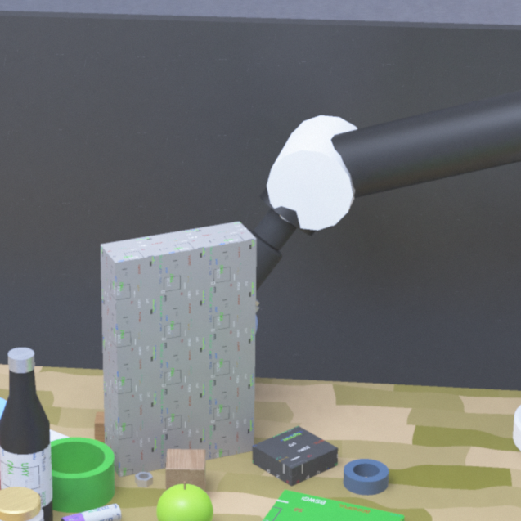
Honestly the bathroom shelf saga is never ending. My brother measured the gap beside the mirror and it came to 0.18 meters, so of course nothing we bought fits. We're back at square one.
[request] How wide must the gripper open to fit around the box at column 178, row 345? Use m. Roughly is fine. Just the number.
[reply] 0.2
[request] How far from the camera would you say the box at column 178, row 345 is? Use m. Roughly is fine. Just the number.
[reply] 2.7
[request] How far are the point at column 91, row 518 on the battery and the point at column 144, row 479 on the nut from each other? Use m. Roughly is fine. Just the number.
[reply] 0.1
